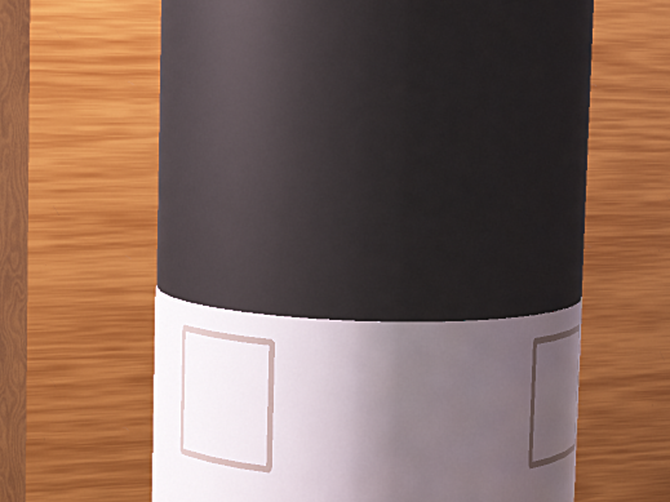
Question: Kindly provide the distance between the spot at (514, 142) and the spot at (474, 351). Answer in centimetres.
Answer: Approximately 4.1 cm.

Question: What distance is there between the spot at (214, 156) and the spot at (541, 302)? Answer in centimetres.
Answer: Roughly 7 cm in a straight line.

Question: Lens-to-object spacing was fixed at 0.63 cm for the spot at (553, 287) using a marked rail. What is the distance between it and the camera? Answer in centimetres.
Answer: About 47.9 cm, going by the photo. Is 0.63 cm a typo?

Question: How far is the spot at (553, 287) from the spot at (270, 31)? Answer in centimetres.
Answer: approx 7.6 cm

